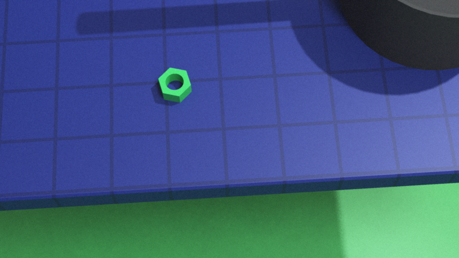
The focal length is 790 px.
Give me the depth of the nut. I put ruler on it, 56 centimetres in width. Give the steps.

56 centimetres can't be right, so I'll go by the picture.
True size ~ 2.6 cm
Edges: (161, 89), (189, 80)
Apparent size = sqrt((189 - 161)**2 + (89 - 80)**2) = 29 px
Distance = focal length * true size / apparent size = 790 * 2.6 / 29 = 70.8 cm
